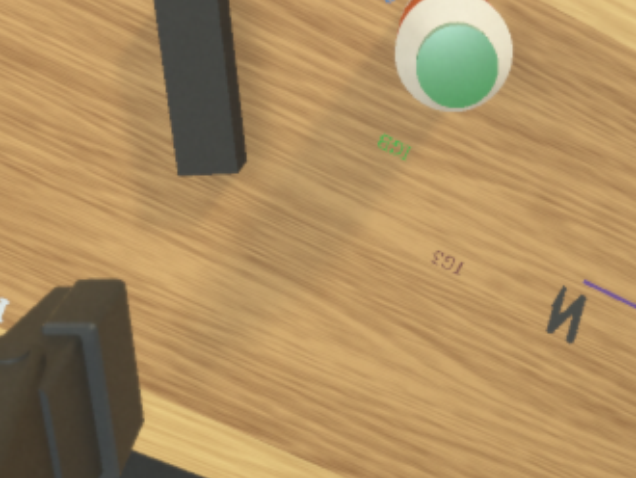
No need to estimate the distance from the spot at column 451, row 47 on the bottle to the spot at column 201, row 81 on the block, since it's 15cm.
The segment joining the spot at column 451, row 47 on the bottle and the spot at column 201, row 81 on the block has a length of 15cm.
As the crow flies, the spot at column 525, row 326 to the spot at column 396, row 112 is 14cm.
